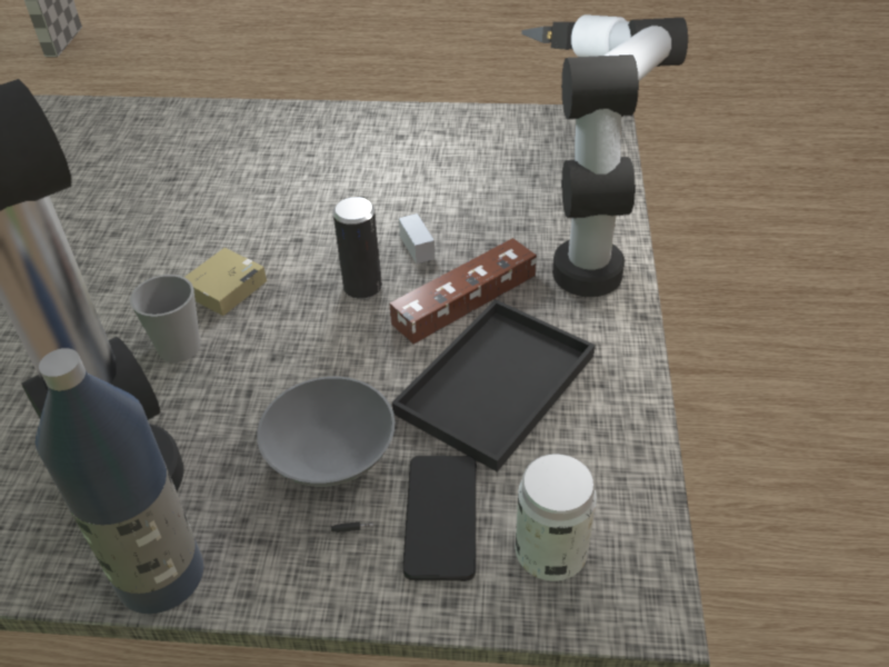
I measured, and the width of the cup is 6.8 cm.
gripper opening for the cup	6.8 cm
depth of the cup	107 cm
